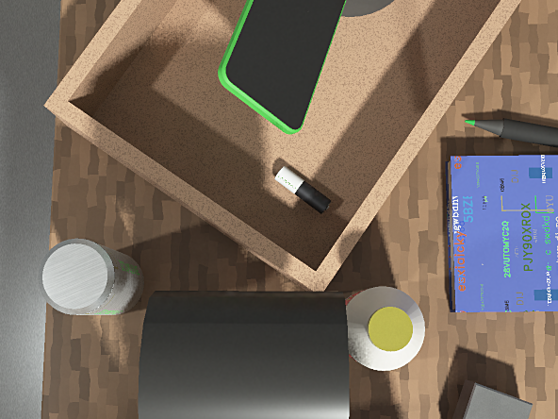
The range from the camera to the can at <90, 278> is 59.4 cm.
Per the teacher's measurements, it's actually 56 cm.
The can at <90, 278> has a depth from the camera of 56 cm.
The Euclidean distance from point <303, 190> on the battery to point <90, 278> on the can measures 19.4 cm.
